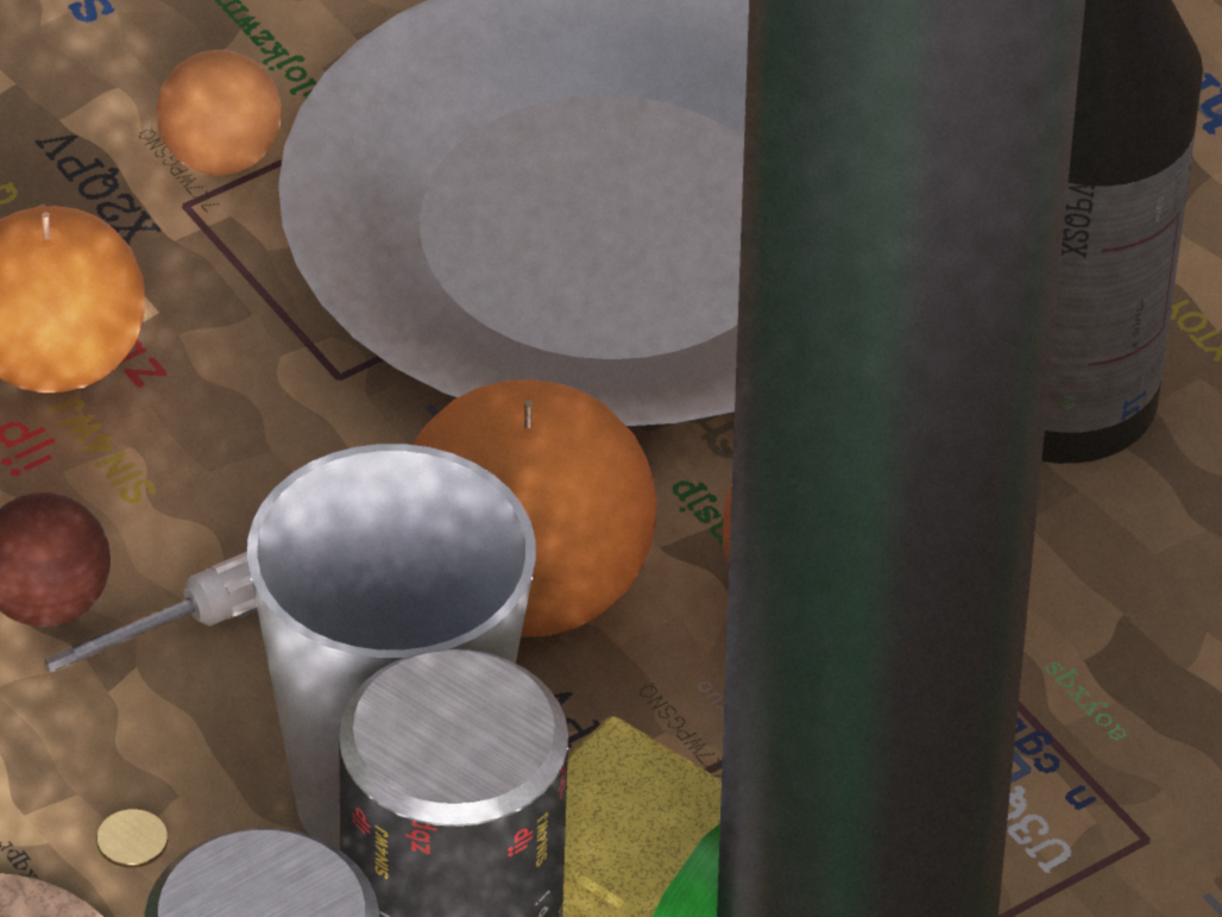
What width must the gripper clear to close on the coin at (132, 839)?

Around 0.02 meters, I'd say.

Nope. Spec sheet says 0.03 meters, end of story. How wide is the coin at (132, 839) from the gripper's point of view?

0.03 meters wide.

